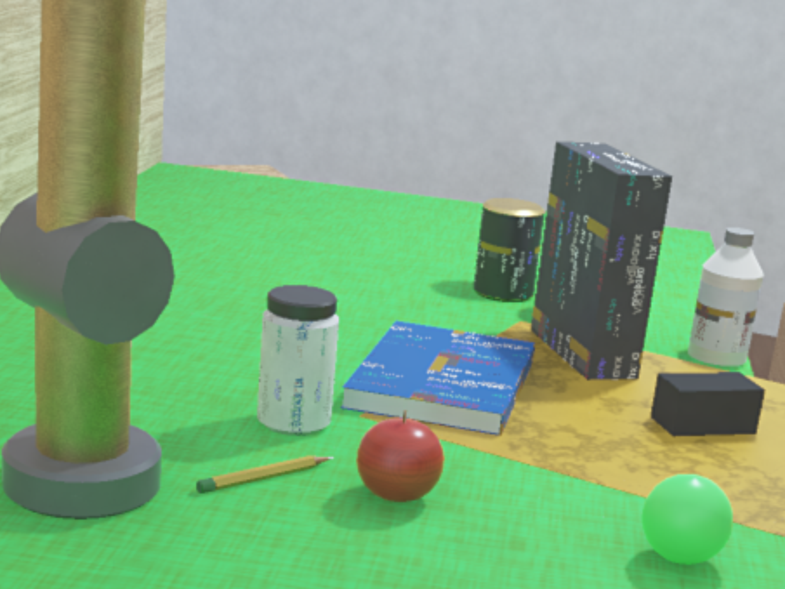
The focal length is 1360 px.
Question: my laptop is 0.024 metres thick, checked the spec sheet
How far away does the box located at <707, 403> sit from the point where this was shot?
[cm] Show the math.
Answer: True size: about 10.0 cm
Edges: (653, 403), (761, 403)
Size in the image = 761 - 653 = 108 px
Depth = focal length * true size / size in the image = 1360 * 10.0 / 108 = 125.9 cm
